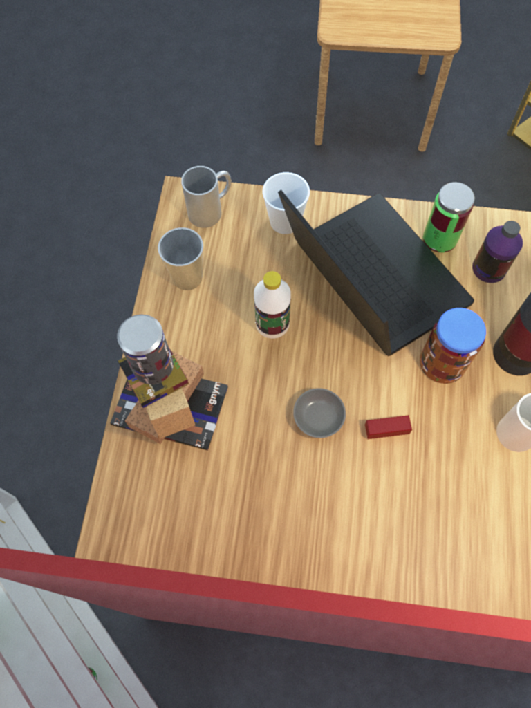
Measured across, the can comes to 64 millimeters.
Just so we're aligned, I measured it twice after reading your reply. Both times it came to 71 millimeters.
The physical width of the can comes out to 71 millimeters.
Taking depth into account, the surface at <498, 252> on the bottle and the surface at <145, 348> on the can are 768 millimeters apart.
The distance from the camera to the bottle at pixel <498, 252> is 1389 millimeters.
